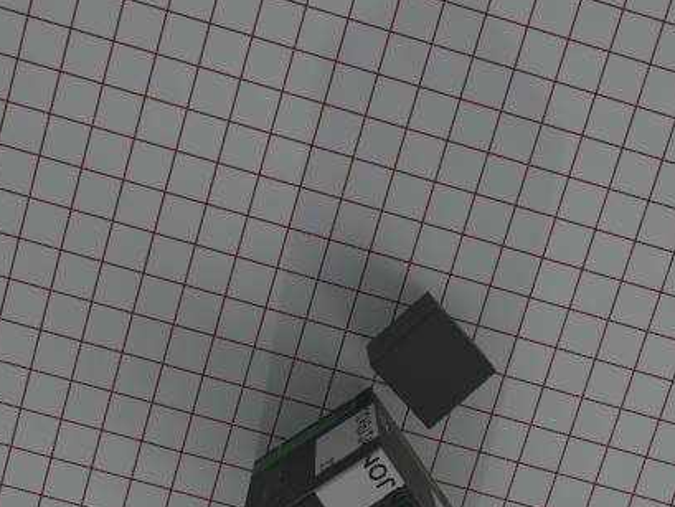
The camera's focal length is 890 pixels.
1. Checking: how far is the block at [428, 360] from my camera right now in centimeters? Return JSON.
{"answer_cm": 32.3}
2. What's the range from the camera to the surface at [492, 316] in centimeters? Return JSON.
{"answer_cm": 35.5}
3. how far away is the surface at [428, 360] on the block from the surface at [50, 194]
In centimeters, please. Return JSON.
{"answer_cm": 15.8}
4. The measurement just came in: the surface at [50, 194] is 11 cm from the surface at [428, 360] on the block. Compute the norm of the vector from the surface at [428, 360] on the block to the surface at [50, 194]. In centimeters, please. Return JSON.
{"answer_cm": 11}
